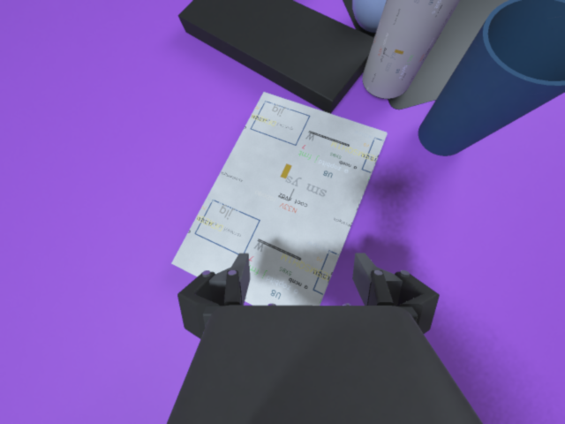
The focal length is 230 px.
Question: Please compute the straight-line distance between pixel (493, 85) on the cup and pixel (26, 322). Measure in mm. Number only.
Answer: 450

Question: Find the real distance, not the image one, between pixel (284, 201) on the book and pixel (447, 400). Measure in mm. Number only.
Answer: 176

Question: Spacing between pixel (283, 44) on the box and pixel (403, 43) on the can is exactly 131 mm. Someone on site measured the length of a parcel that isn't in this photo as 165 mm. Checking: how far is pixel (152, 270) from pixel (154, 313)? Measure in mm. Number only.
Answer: 41

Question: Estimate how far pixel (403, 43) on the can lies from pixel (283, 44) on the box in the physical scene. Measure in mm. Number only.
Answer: 131

